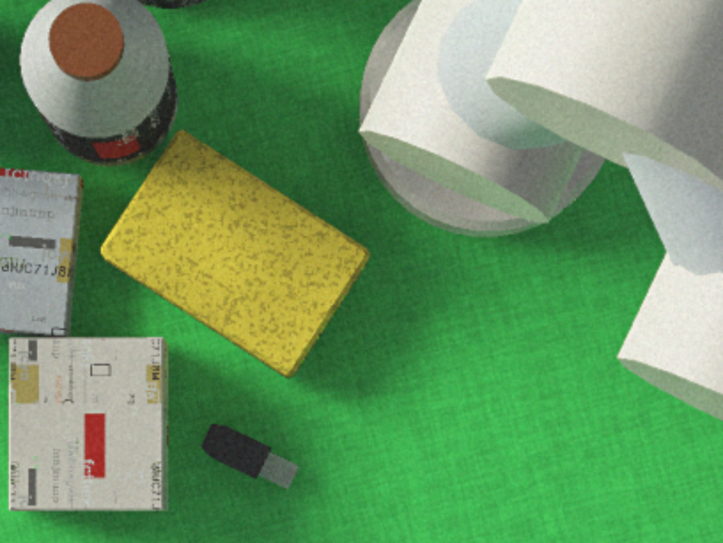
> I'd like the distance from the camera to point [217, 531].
1.37 meters
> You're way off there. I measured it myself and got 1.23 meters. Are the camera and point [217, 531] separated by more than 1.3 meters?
No
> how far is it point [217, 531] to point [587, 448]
0.15 meters
